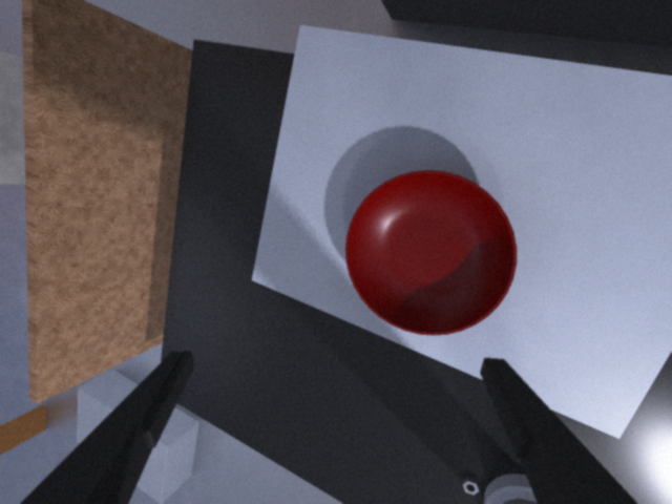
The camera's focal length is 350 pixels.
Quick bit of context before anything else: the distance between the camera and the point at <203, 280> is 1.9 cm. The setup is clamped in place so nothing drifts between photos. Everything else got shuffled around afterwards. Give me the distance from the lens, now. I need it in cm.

That 1.9 cm doesn't fit this picture. I'd estimate 54.9 cm.

